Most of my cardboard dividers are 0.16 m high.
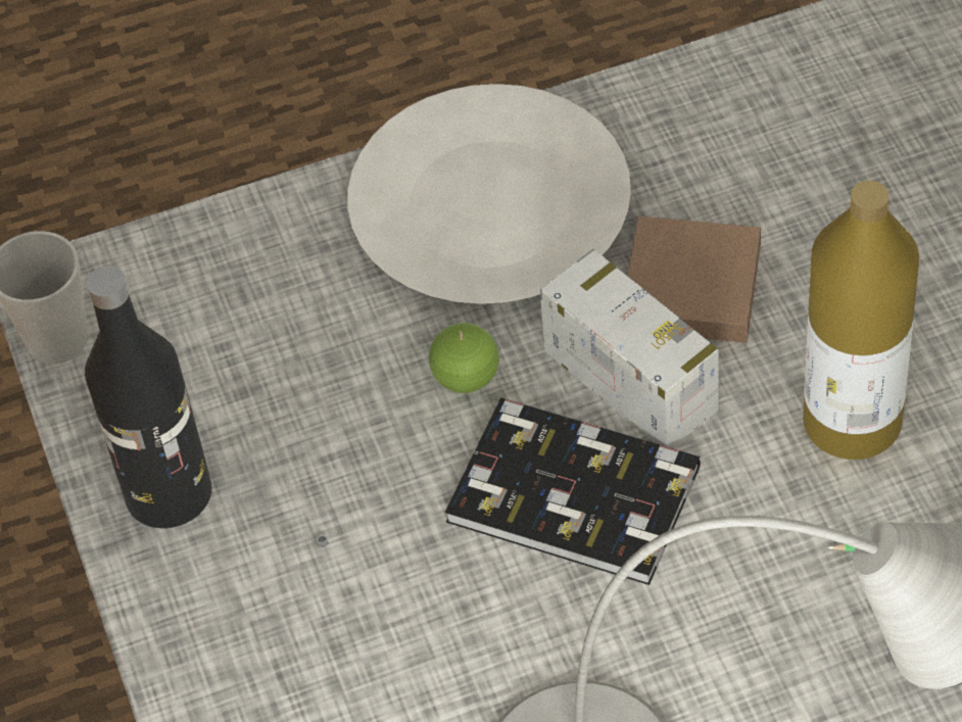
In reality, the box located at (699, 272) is 0.11 m wide.
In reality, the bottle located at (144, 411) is 0.07 m wide.
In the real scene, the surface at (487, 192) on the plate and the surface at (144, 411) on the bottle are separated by 0.48 m, point to point.
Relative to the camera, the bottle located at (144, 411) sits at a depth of 2.18 m.
